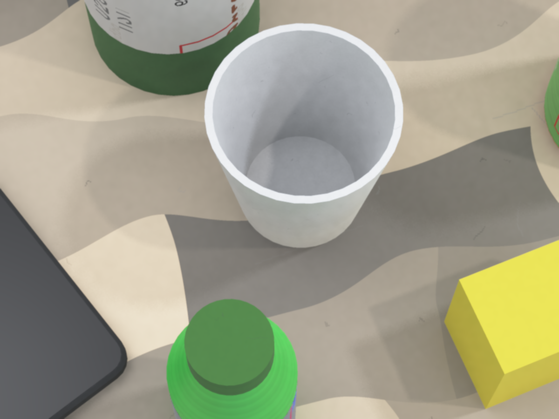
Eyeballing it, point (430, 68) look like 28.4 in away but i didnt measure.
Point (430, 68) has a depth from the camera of 26.4 in.
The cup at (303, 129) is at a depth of 25.5 in.
